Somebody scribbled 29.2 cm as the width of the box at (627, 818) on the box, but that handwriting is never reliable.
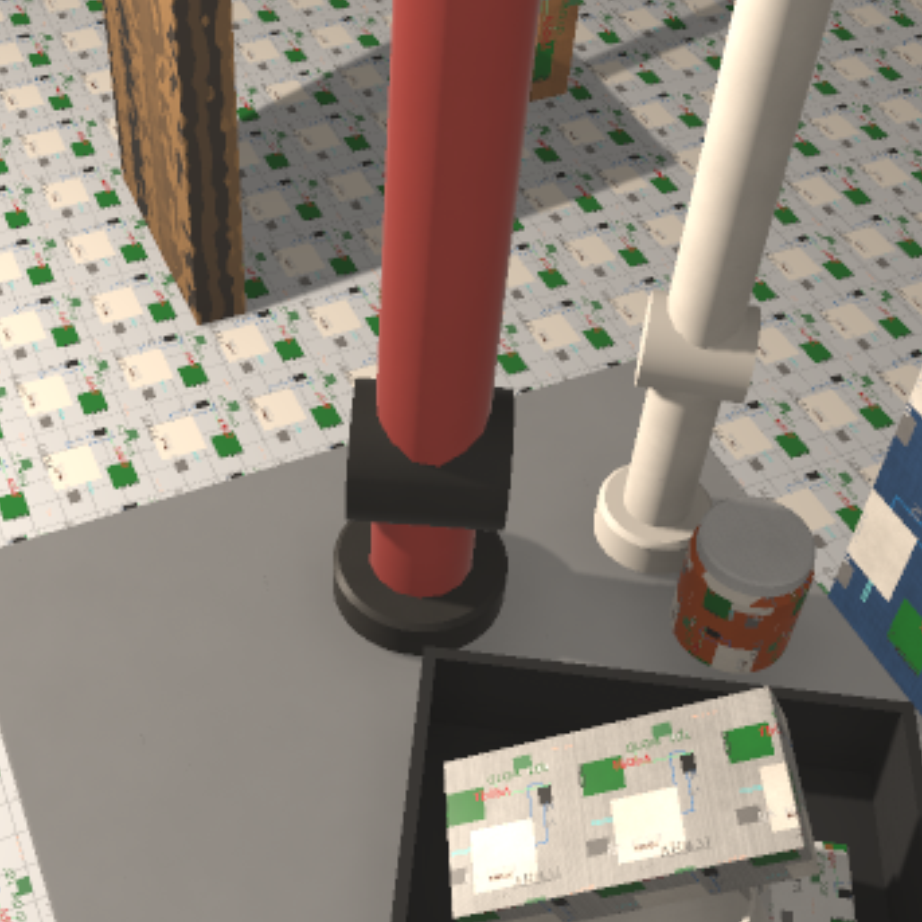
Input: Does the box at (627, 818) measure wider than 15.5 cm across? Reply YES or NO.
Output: NO
